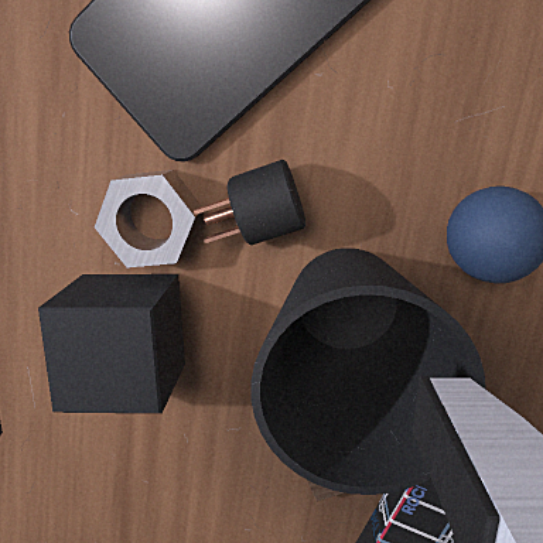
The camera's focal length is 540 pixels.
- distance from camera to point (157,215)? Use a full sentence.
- The camera is separated from point (157,215) by 25.1 centimeters.
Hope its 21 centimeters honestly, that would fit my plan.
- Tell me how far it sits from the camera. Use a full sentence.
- The distance from the camera to point (157,215) is 25.1 centimeters.
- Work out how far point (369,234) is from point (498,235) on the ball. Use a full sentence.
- The segment joining point (498,235) on the ball and point (369,234) has a length of 5.9 centimeters.
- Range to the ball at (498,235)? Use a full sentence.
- Measured from the camera, the ball at (498,235) is 20.5 centimeters away.
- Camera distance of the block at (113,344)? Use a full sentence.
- In camera coordinates, the block at (113,344) has a depth of 21.9 centimeters.
